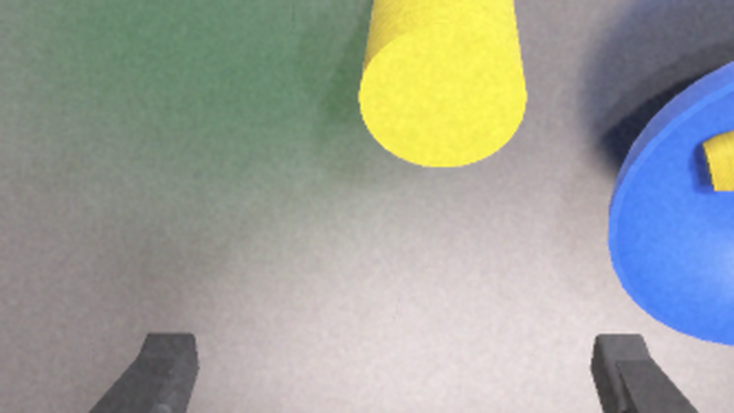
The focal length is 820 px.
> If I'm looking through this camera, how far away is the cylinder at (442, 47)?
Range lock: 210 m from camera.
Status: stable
About 211 millimetres, going by the photo. Is 210 m a typo?
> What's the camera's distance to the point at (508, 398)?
422 millimetres
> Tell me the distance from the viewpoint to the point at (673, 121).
259 millimetres
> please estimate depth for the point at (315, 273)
374 millimetres
